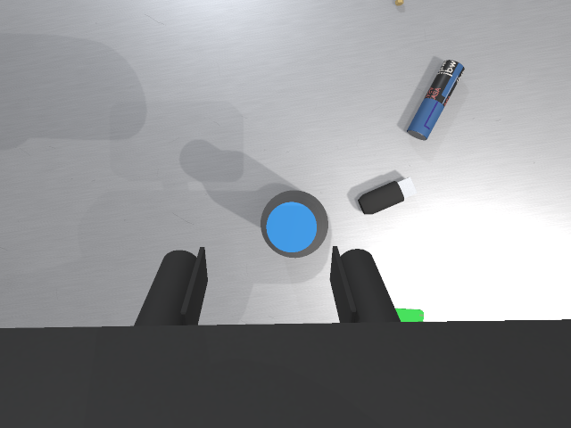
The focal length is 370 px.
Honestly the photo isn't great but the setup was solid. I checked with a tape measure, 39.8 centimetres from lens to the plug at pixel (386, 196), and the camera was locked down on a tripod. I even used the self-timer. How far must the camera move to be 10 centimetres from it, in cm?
29.8

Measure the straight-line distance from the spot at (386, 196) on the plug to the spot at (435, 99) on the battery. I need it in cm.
11.3

